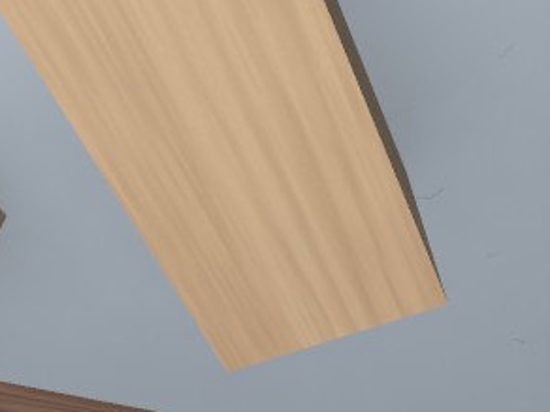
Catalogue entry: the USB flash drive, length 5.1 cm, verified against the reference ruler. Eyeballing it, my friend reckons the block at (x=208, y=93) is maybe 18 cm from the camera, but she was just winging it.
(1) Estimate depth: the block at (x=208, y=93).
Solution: 13.9 cm
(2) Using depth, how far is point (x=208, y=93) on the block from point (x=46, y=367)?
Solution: 14.6 cm
